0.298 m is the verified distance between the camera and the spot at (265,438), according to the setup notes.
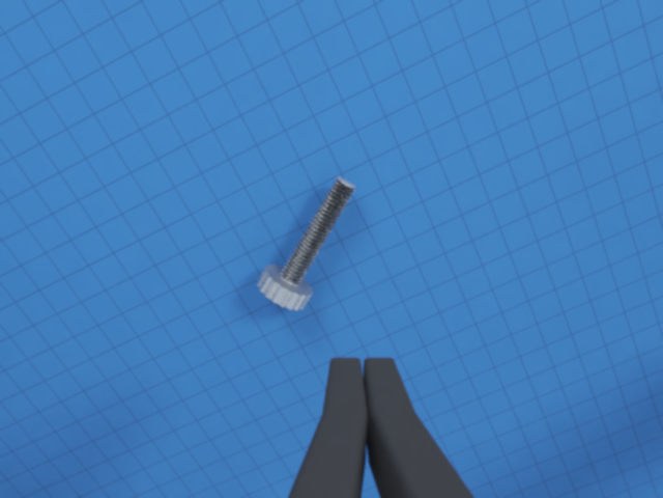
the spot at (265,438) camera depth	0.298 m
